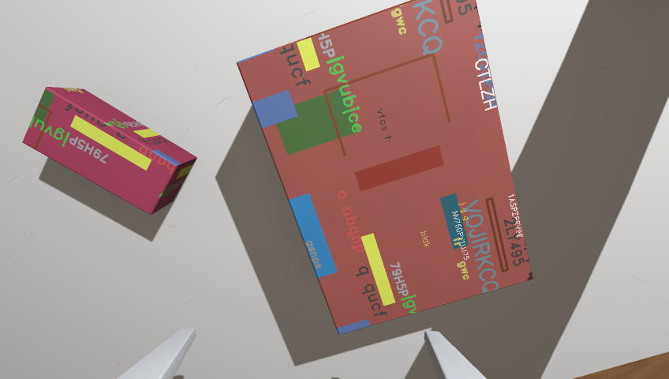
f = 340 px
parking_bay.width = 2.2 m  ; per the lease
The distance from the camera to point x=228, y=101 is 0.225 m.
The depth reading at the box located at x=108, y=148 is 0.2 m.
